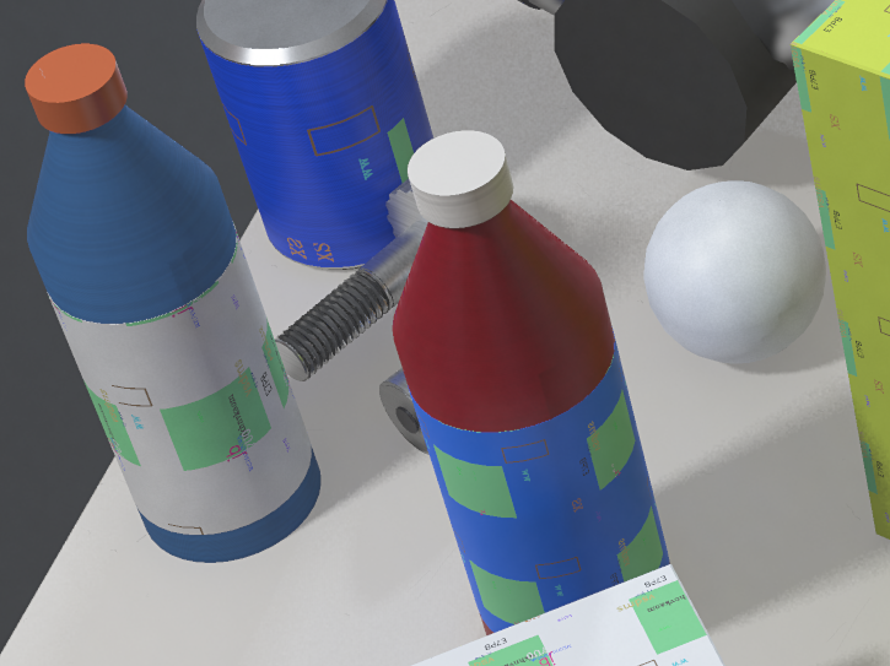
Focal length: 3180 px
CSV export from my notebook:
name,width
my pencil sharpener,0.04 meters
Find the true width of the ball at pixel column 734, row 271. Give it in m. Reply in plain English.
0.065 meters, roughly.
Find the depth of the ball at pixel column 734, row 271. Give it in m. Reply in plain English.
1.133 meters, roughly.
